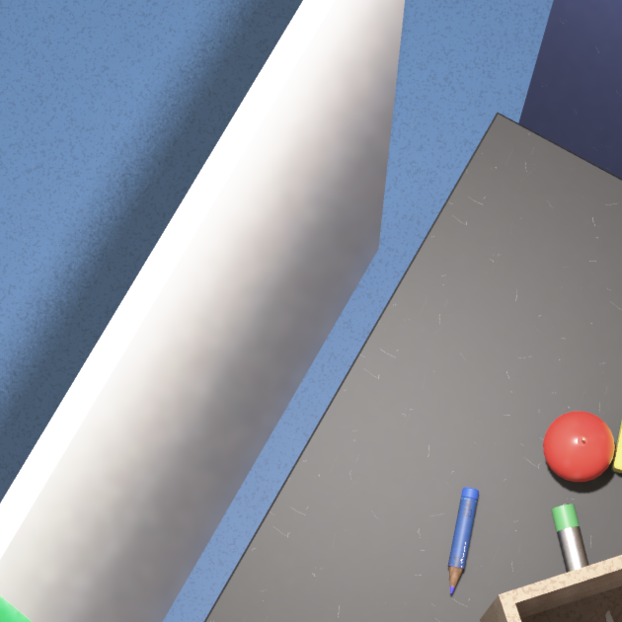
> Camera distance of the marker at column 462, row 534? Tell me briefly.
Approximately 2.06 m.
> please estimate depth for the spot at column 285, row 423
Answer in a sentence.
The spot at column 285, row 423 sits about 2.88 m away.
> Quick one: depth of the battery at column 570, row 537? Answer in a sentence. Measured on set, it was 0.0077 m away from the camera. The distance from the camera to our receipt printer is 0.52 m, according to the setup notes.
I think there's been a mix-up: it looks like 2.06 m, not 0.0077 m.
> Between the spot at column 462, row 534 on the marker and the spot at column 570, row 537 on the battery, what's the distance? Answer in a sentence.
My estimate is 0.09 m.
